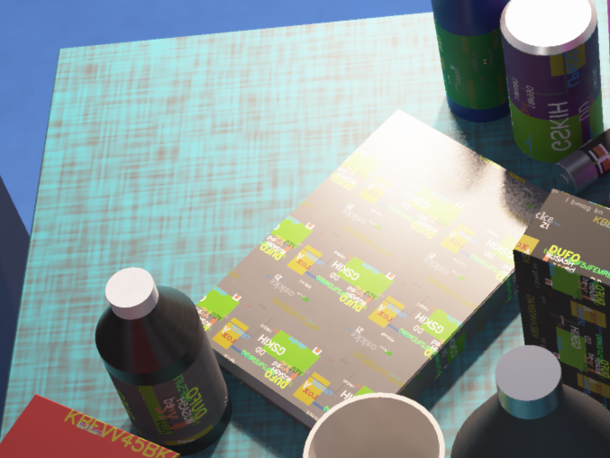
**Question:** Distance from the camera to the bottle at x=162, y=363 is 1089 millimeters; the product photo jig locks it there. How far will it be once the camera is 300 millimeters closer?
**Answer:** 789 millimeters

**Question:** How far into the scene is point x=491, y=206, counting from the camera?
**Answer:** about 1220 millimeters

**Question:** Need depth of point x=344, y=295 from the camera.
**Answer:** about 1195 millimeters

